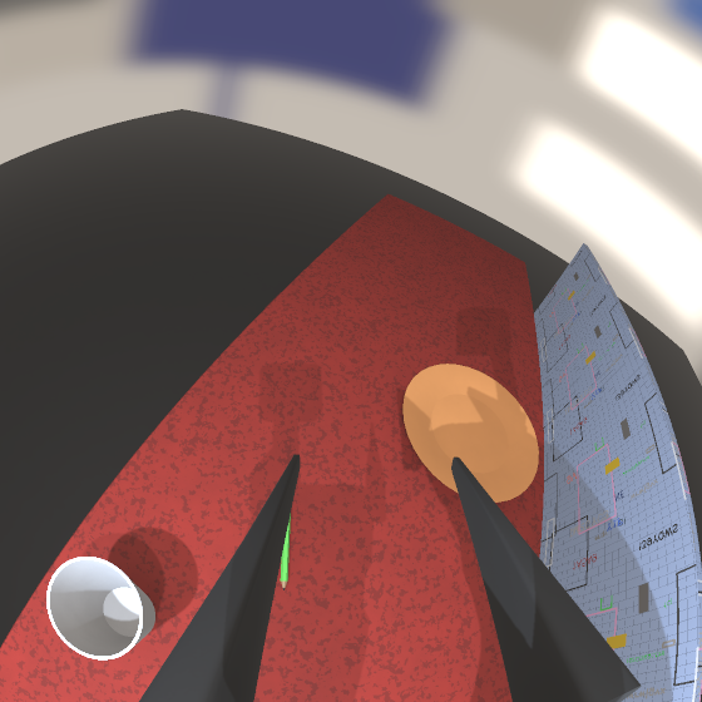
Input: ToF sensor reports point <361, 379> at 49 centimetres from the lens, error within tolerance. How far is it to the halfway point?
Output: 24.5 centimetres.
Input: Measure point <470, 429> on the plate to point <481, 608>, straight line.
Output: 24.9 centimetres.
